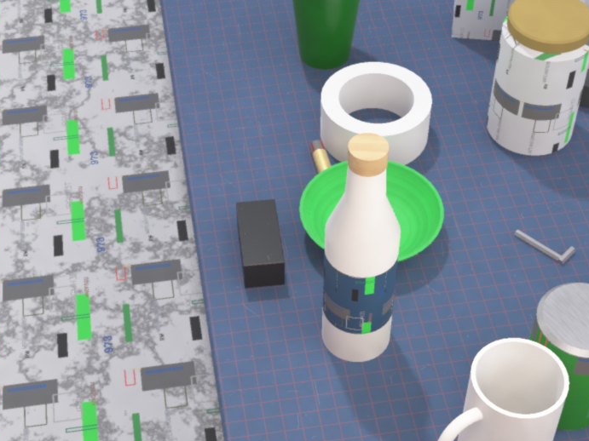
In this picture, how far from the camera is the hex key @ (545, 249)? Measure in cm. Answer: 111.5 centimeters
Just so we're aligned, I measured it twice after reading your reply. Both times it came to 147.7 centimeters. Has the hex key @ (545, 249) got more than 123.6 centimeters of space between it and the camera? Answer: Yes
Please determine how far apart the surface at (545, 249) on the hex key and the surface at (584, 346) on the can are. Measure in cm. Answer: 28.5 centimeters
